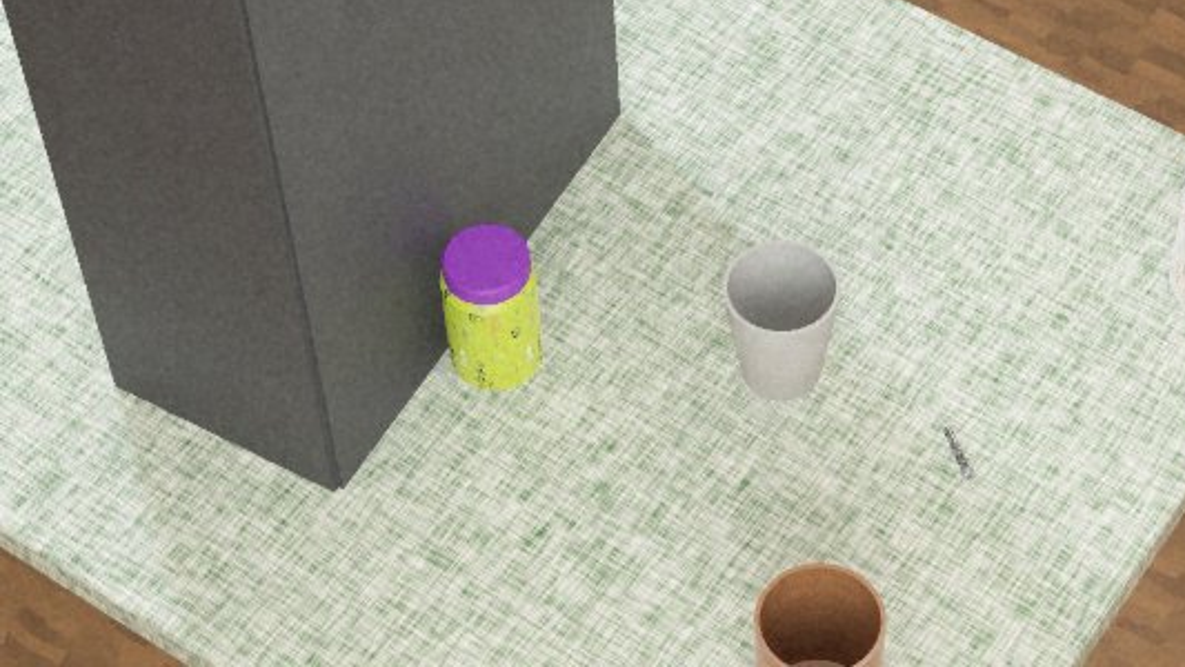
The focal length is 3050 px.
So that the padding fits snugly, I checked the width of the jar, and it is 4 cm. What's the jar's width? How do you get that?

True size = 4.0 cm (given)
So the width is 4.0 cm.
